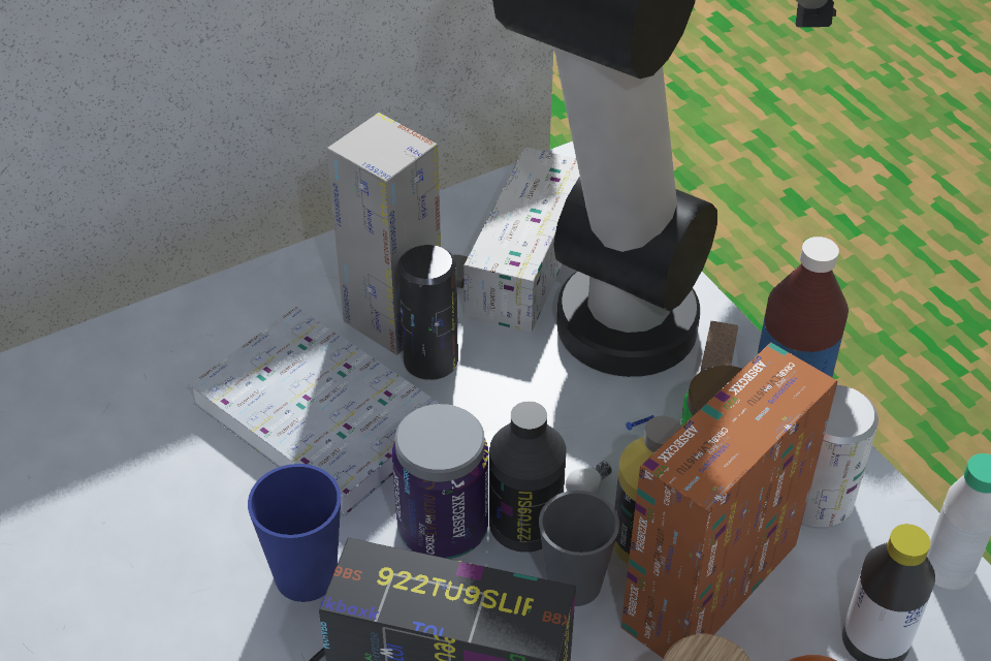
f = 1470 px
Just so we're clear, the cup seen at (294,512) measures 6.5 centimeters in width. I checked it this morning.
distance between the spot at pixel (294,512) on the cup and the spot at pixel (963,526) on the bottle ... 54.9 centimeters
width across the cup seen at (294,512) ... 6.5 centimeters
